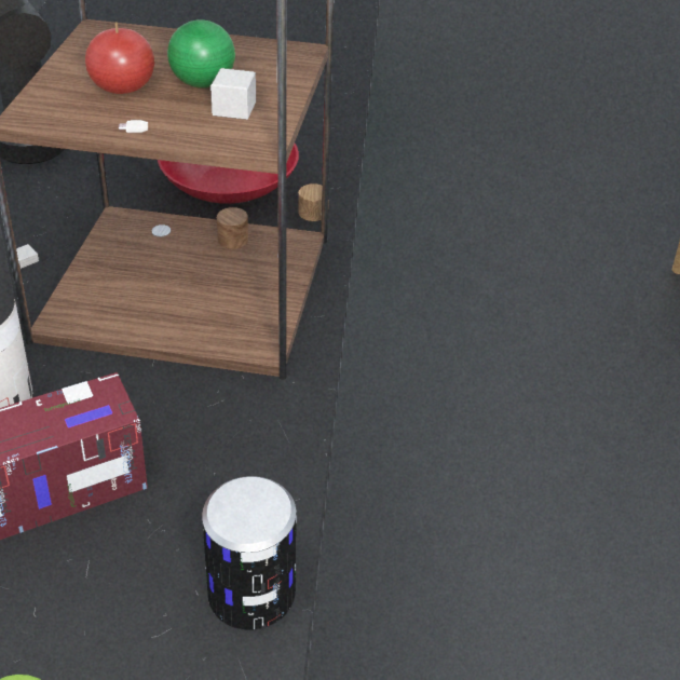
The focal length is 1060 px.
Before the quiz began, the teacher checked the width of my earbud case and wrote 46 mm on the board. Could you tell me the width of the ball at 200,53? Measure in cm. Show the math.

Distance from the camera ≈ 103.1 cm
Edges: (175, 73), (224, 31)
Span in pixels = √((224 − 175)² + (73 − 31)²) = 65 px
Physical span = distance from the camera × span in pixels ÷ focal length = 103.1 × 65 ÷ 1060 = 6.3 cm
